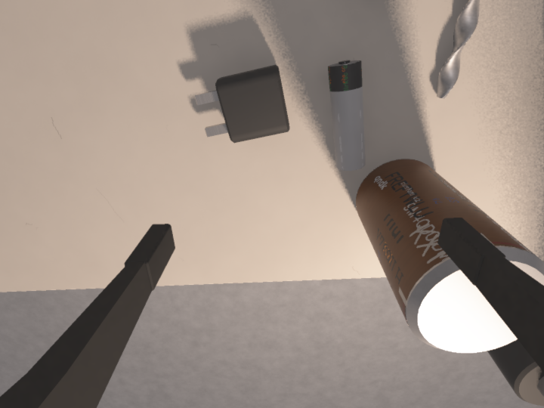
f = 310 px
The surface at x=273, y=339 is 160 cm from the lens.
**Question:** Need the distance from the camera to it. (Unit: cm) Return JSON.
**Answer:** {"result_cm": 160}

